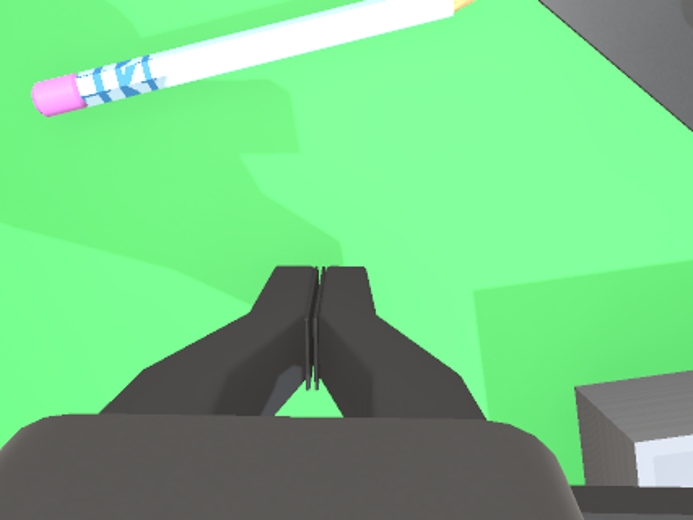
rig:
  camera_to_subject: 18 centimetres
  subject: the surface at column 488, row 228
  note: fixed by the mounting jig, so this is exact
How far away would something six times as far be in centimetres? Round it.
108 centimetres.
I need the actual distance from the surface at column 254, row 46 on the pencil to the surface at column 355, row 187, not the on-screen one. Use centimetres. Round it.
~4 centimetres.
